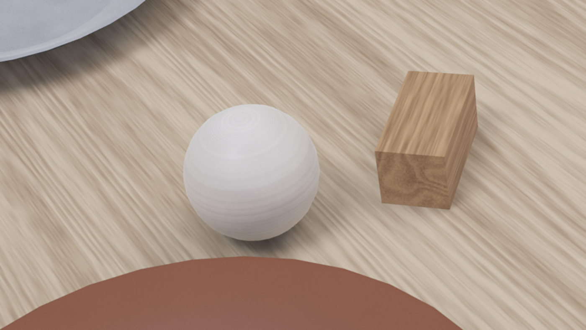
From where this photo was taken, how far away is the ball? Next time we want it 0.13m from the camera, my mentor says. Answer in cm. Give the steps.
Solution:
Physical span ≈ 5.5 cm
Endpoints: (203, 124), (299, 220)
Span in the image = √((299 − 203)² + (220 − 124)²) = 136 px
Focal length ≈ 1370 px
Depth = focal length × physical span / span in the image = 1370 × 5.5 / 136 = 55.4 cm
